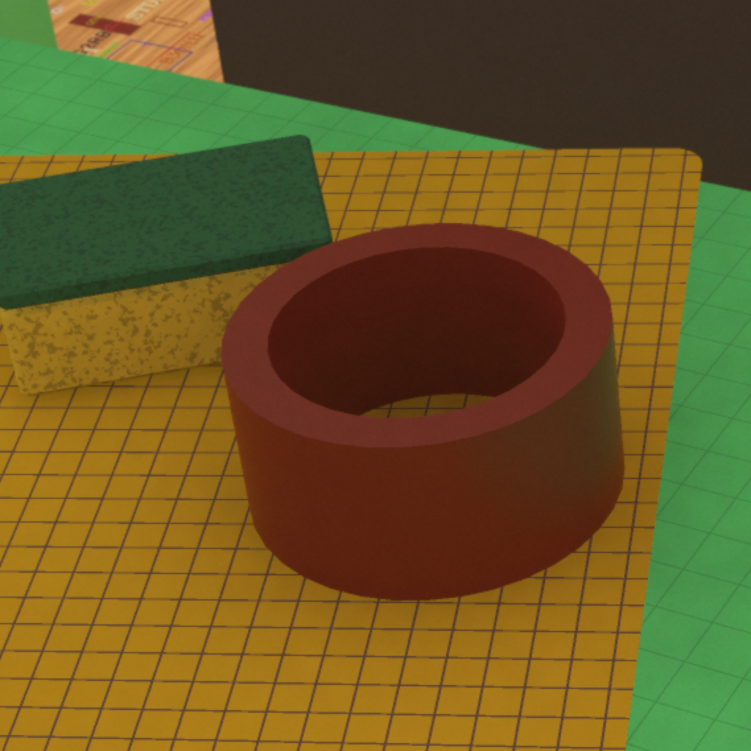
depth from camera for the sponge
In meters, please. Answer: ~0.729 m.
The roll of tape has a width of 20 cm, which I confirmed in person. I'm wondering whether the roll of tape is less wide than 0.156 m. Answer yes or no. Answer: No.
